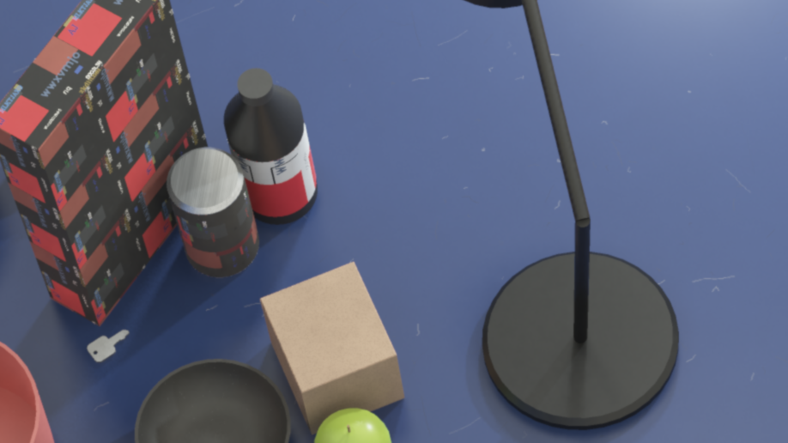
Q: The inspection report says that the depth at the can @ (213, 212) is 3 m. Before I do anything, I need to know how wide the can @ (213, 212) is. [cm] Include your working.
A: Depth = 300.0 cm (given)
Edge pixels: (177, 221), (250, 203)
Size in pixels = sqrt((250 - 177)^2 + (221 - 203)^2) = 75 px
Focal length ≈ 3480 px
Actual size = depth * size in pixels / focal length = 300.0 * 75 / 3480 = 6.5 cm
